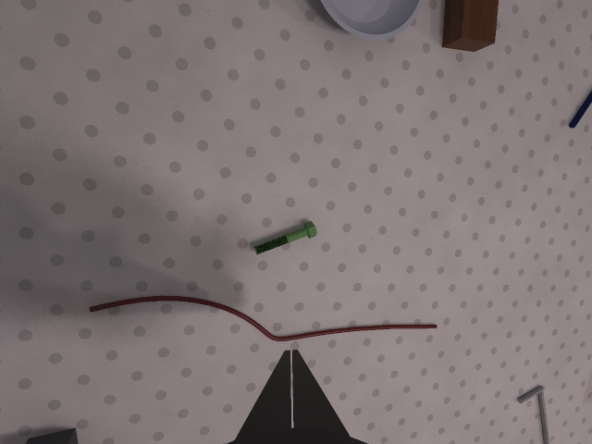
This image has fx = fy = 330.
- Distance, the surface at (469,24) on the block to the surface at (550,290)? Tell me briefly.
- Estimated: 242 mm.
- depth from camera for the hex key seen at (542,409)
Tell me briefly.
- Around 314 mm.
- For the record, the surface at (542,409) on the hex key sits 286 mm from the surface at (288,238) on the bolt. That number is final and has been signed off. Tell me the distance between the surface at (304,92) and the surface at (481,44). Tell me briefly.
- 118 mm
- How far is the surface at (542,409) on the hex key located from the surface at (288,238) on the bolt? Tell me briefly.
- It comes to 286 mm.
